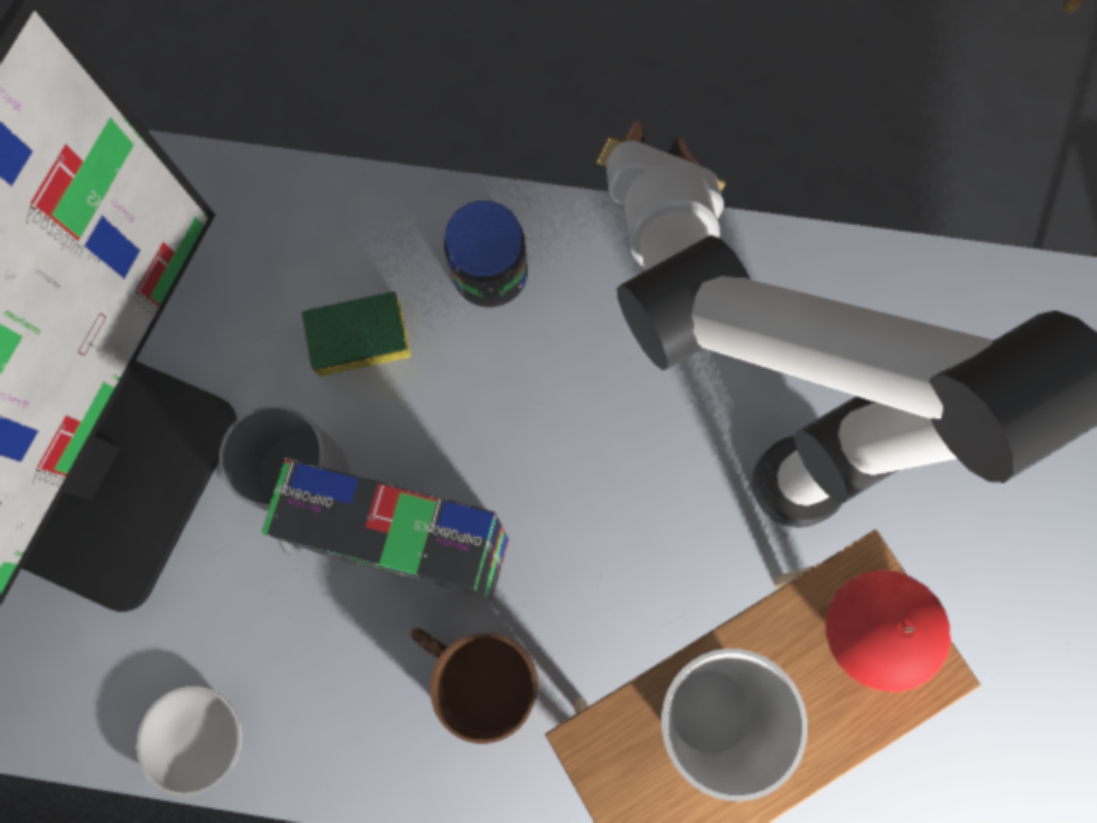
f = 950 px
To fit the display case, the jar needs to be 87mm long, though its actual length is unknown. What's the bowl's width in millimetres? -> roughly 89 millimeters
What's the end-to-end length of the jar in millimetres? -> Approximately 103 millimeters.
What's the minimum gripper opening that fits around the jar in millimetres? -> 72 millimeters or so.
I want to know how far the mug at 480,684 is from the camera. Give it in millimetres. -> Somewhere near 866 millimeters.
